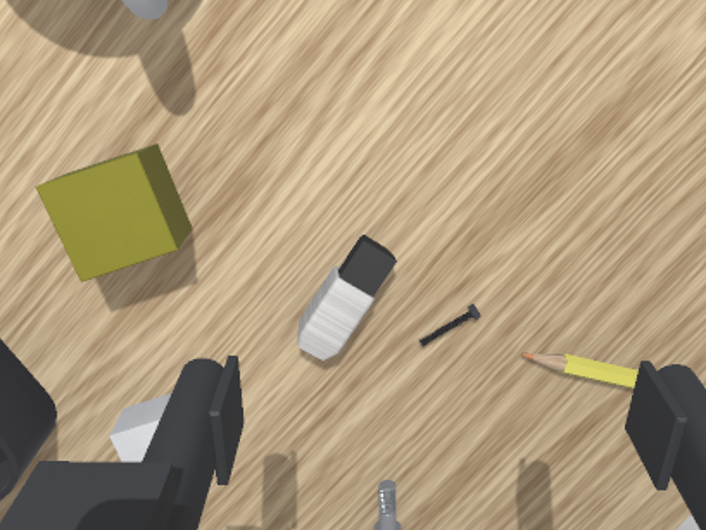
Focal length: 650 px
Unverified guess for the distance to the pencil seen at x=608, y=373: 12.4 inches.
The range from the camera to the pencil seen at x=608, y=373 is 10.9 inches.
